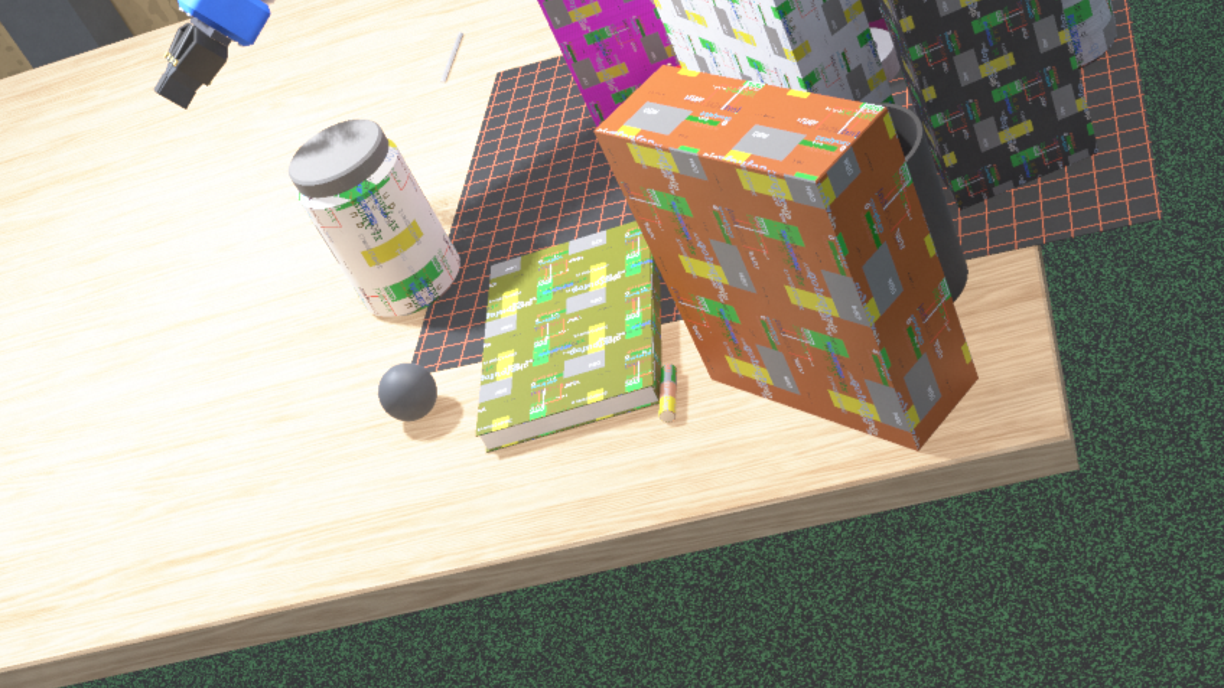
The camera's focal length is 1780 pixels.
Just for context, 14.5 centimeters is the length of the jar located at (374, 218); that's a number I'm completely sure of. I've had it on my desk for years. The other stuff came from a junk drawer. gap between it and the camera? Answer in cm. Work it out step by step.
Real span = 14.5 cm (your figure)
Edges: (323, 129), (424, 308)
Apparent span = √((424 - 323)² + (308 - 129)²) = 206 px
Depth = focal length · real span / apparent span = 1780 · 14.5 / 206 = 125.3 cm
